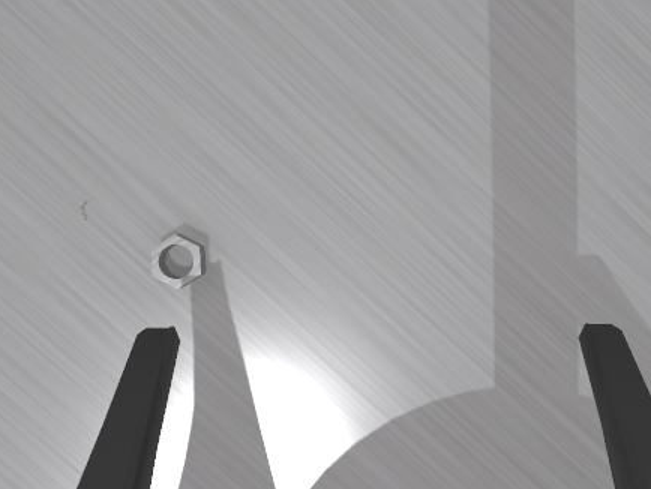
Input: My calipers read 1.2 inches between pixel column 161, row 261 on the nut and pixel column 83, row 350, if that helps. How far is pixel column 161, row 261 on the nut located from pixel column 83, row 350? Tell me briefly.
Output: It's 1.2 inches.
